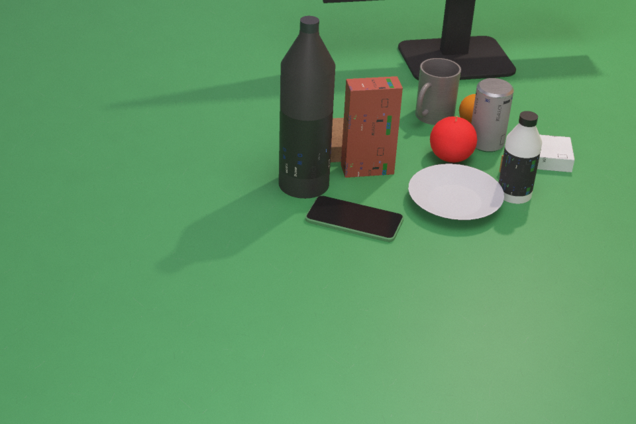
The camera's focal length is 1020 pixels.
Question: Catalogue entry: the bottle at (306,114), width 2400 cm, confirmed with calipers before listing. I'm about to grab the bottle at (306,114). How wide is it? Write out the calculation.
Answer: 2400 cm can't be right, so I'll go by the picture.
Depth ≈ 164.4 cm
Endpoints: (279, 106), (332, 107)
Apparent size = sqrt((332 - 279)^2 + (107 - 106)^2) = 53 px
True size = depth * apparent size / focal length = 164.4 * 53 / 1020 = 8.5 cm
